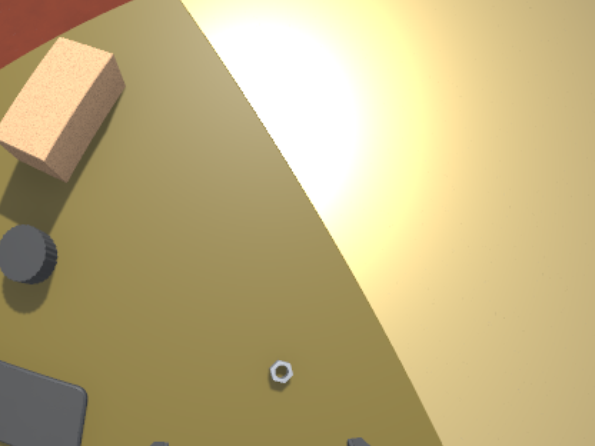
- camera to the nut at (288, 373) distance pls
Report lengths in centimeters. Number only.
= 30.9
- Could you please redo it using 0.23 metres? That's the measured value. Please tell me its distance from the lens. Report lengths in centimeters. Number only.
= 23
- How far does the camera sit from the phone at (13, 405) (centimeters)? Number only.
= 19.4
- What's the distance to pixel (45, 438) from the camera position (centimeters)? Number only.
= 19.3
